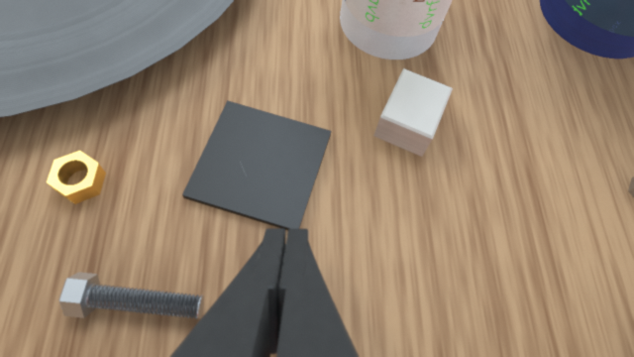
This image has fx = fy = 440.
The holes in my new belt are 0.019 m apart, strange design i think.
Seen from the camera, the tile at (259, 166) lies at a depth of 0.175 m.
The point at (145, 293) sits 0.146 m from the camera.
